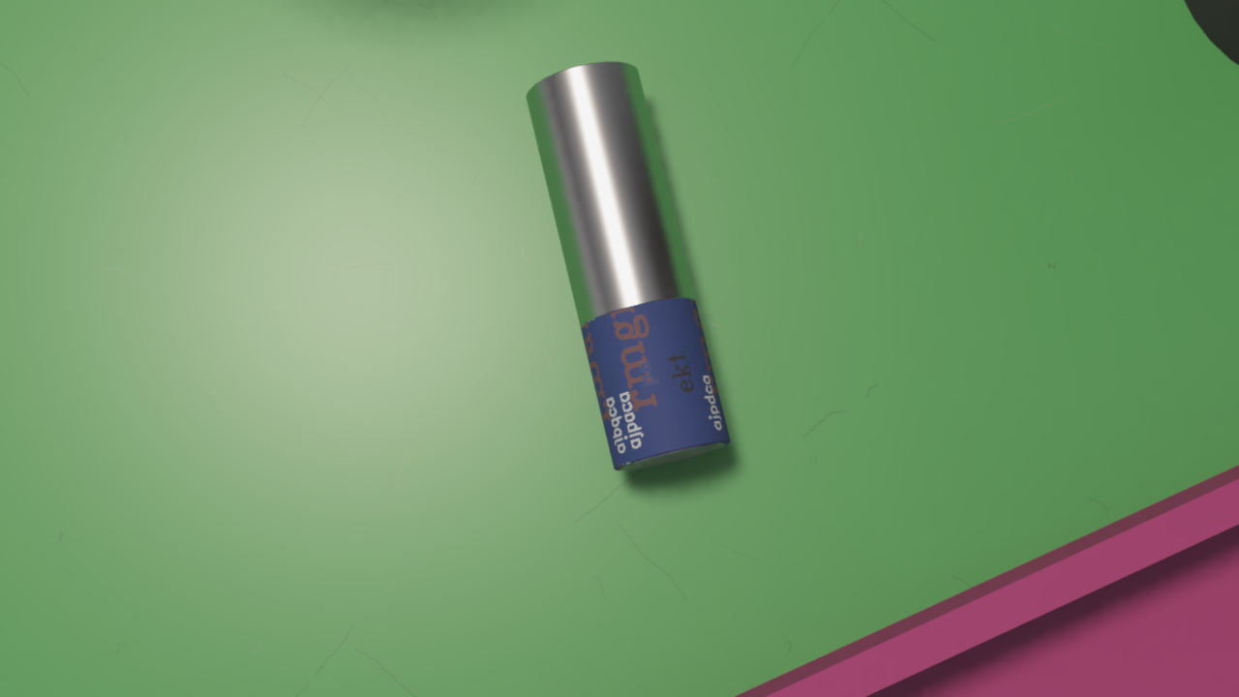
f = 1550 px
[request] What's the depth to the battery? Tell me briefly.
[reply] The battery sits 26.6 centimetres from the camera.
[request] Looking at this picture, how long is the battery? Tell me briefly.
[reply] Along its longest axis, the battery measures 7.1 centimetres.
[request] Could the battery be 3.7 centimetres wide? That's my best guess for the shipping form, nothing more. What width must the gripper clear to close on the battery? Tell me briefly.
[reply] For the battery, the width is 2 centimetres.
